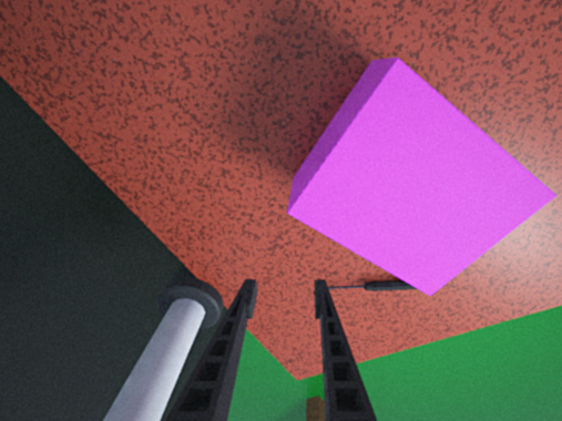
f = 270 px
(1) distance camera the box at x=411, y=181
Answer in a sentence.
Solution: Seen from the camera, the box at x=411, y=181 lies at a depth of 7.8 inches.
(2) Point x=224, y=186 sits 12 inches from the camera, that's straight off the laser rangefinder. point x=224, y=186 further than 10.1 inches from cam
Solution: yes
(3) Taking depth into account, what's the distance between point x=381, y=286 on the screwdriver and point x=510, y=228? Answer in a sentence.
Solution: In the real scene, point x=381, y=286 on the screwdriver and point x=510, y=228 are separated by 6.6 inches, point to point.
